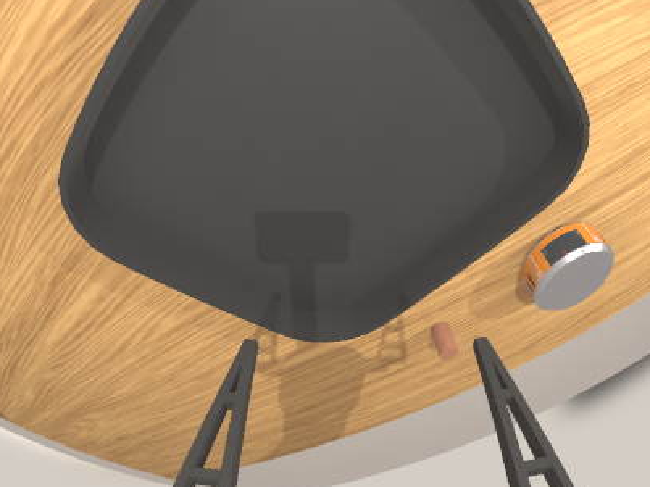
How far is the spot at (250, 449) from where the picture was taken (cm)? About 54.9 cm.
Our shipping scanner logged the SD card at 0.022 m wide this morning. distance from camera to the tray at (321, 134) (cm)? About 20.5 cm.
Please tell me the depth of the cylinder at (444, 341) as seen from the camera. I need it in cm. About 33.2 cm.
